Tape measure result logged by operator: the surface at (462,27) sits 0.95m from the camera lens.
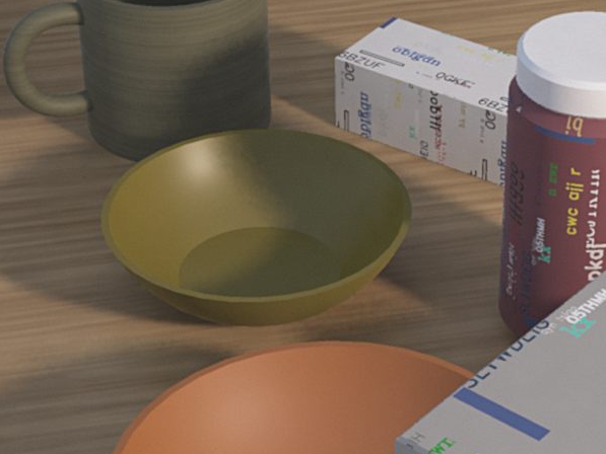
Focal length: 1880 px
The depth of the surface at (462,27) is 0.95m.
